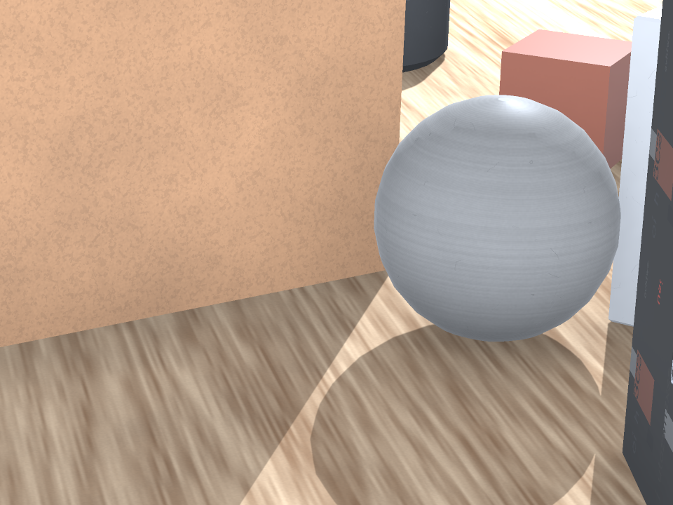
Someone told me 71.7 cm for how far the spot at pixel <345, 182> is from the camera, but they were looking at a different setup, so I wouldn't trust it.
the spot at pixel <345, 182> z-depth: 59.2 cm.
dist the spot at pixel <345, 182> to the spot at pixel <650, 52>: 9.9 cm.
